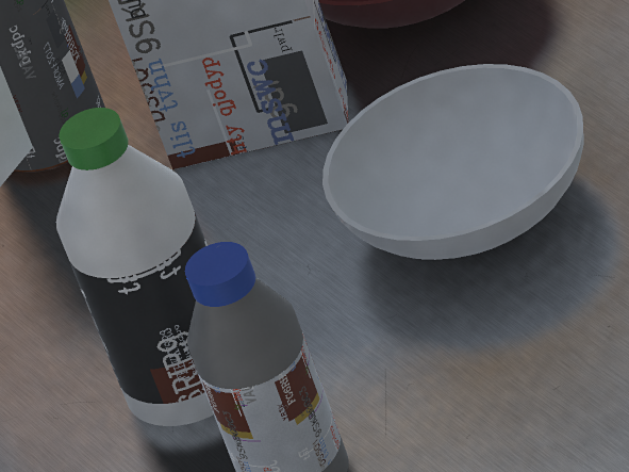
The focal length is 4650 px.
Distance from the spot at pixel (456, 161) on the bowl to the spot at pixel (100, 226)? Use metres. about 0.24 m
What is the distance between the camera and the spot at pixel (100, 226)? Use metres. about 2.19 m
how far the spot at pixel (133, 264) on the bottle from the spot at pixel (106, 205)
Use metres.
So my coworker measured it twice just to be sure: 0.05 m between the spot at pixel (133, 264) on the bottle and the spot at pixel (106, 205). 0.05 m
